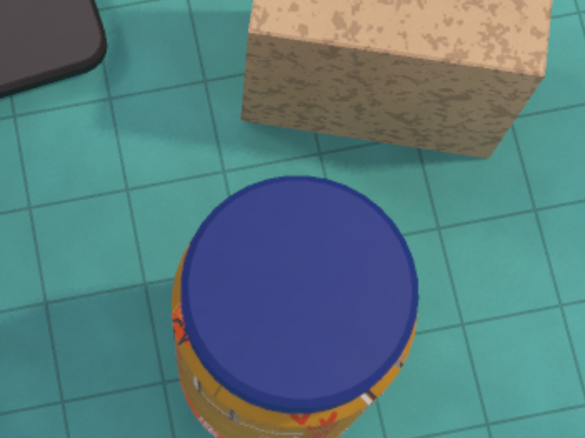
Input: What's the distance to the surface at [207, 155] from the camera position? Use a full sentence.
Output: The surface at [207, 155] sits 0.443 m from the camera.
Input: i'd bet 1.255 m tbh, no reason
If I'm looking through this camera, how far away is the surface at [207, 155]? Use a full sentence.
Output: Seen from the camera, the surface at [207, 155] lies at a depth of 0.443 m.
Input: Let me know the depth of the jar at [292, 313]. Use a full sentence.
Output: The distance between the lens and the jar at [292, 313] is 0.314 m.
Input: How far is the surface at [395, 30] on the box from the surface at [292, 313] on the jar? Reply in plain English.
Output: Straight-line distance, the surface at [395, 30] on the box to the surface at [292, 313] on the jar: 0.102 m.
